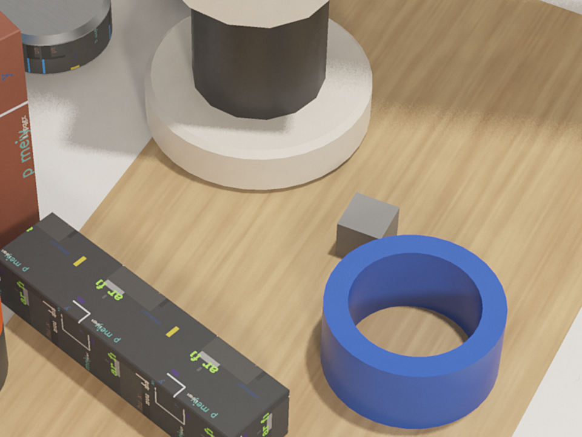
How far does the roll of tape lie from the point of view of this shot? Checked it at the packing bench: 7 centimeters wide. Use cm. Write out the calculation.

True size ~ 7.0 cm, as given
Endpoints: (321, 318), (502, 344)
Size in the image = sqrt((502 - 321)**2 + (344 - 318)**2) = 183 px
Focal length ~ 2050 px
Depth = focal length * true size / size in the image = 2050 * 7.0 / 183 = 78.4 cm
